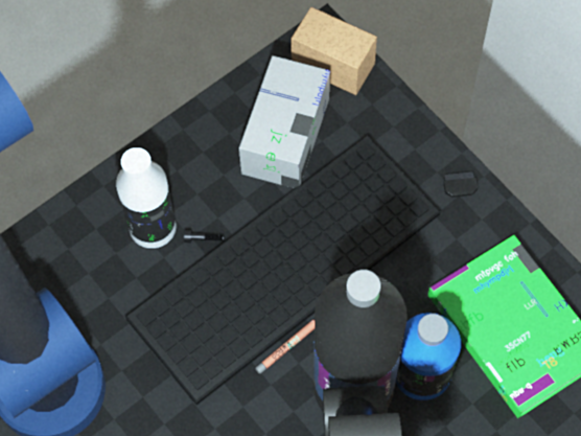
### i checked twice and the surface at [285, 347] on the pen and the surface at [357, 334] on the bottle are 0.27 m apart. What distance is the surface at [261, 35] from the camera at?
About 2.75 m

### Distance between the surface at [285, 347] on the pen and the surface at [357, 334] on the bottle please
0.27 m

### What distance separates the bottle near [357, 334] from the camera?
About 1.27 m

